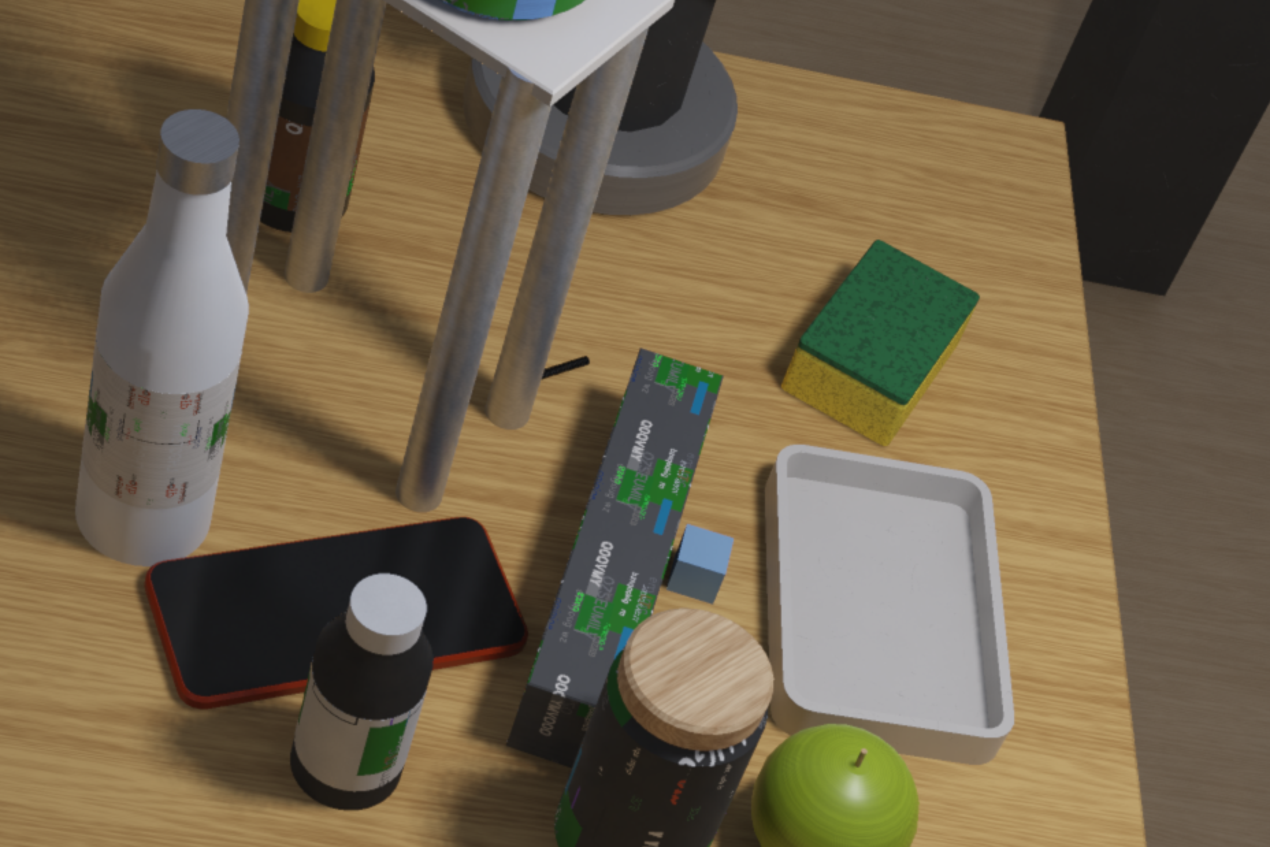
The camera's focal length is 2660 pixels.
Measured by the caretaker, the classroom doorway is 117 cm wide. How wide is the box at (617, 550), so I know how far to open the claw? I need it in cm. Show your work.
Depth ≈ 117.1 cm
Opposite edges: (574, 547), (663, 577)
Span in the image = √((663 − 574)² + (577 − 547)²) = 94 px
Actual span = depth × span in the image / focal length = 117.1 × 94 / 2660 = 4.1 cm
